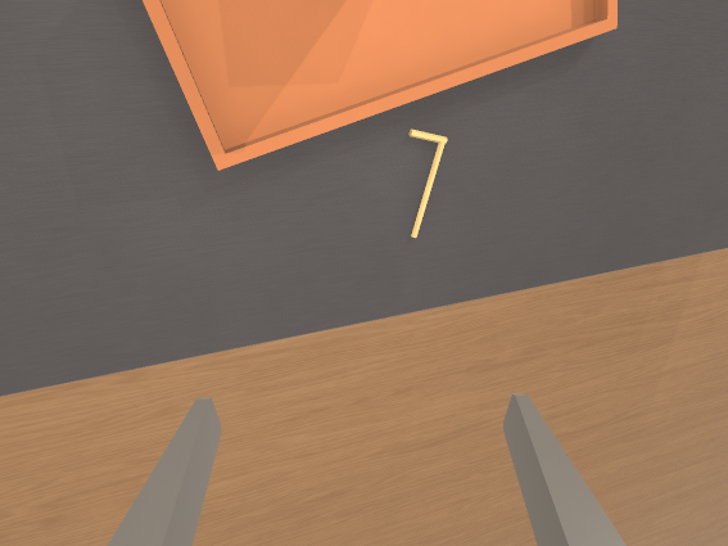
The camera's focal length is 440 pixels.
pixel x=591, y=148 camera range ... 32.2 centimeters
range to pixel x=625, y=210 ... 35.9 centimeters
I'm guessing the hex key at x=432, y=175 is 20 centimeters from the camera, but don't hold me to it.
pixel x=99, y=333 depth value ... 26.8 centimeters
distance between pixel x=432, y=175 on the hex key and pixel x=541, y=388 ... 143.6 centimeters
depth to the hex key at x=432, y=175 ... 28.7 centimeters
